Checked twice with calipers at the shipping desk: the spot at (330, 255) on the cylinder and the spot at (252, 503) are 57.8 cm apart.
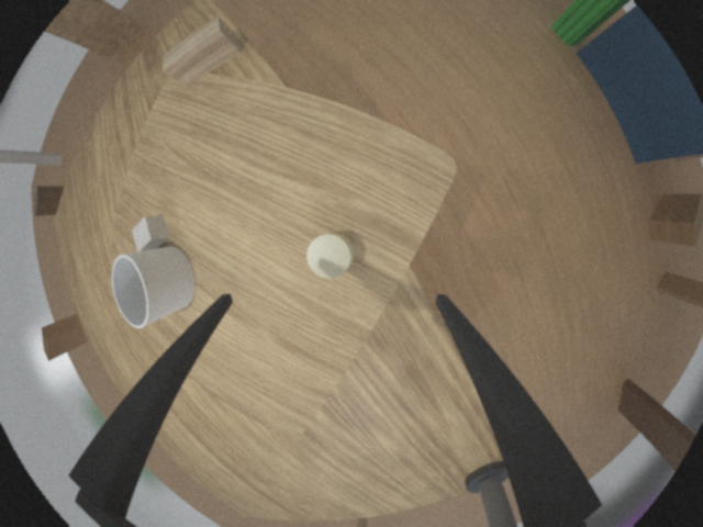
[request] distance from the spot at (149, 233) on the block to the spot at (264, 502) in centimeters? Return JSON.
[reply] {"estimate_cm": 52.7}
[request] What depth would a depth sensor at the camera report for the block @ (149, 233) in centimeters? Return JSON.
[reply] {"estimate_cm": 18}
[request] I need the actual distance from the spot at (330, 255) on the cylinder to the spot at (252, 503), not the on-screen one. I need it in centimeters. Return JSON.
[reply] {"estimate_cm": 57.8}
